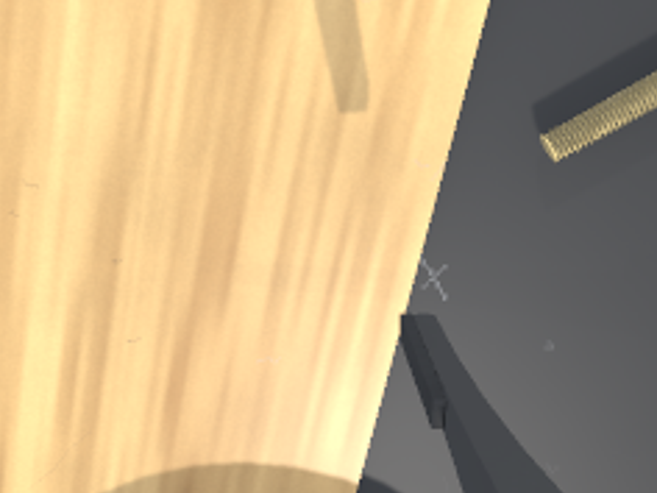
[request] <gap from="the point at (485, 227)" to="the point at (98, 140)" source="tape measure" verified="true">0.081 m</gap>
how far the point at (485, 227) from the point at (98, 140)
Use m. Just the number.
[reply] 0.081
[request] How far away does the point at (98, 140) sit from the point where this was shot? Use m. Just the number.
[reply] 0.165
